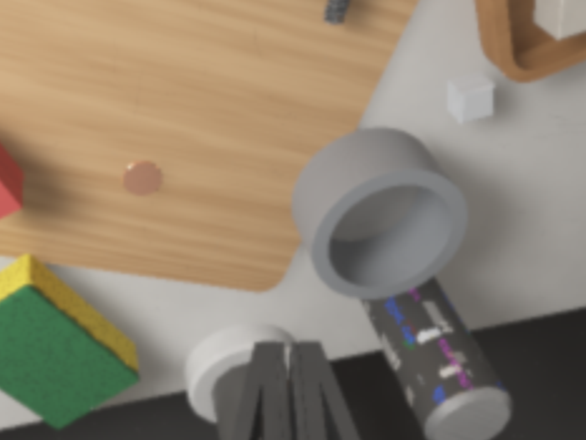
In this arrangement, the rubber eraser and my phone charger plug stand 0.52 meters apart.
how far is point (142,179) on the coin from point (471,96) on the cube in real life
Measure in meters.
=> roughly 0.195 meters
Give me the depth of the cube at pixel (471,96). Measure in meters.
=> I'd say 0.435 meters.
